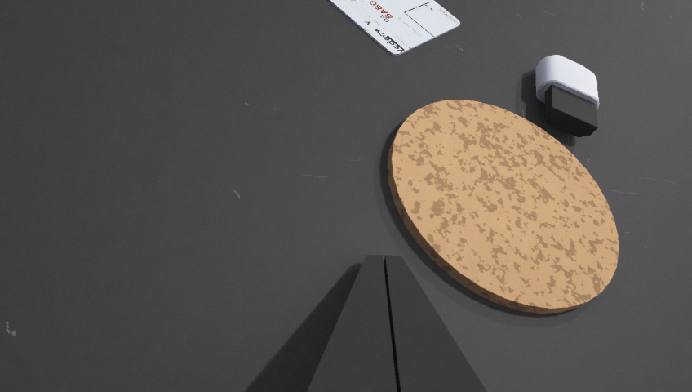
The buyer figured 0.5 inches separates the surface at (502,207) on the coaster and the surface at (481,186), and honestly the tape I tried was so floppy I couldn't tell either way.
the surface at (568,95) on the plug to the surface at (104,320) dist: 7.5 inches
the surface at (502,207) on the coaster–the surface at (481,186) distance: 0.4 inches
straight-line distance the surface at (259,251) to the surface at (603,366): 4.2 inches
